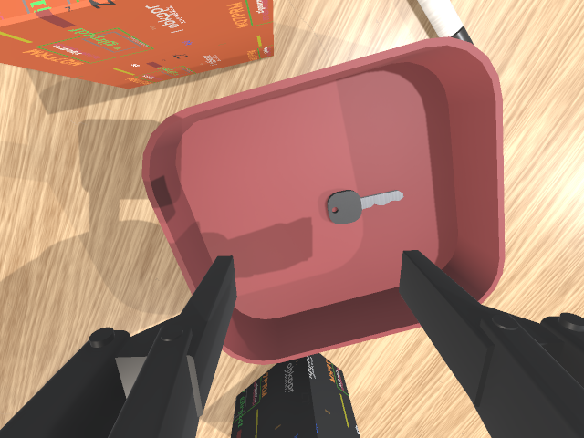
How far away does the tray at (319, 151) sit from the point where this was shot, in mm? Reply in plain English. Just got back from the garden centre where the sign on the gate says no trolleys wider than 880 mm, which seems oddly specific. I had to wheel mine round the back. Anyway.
Around 169 mm.
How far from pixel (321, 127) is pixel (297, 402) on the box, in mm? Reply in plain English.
They're about 166 mm apart.
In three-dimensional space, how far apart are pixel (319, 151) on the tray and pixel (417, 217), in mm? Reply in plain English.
That's roughly 77 mm.
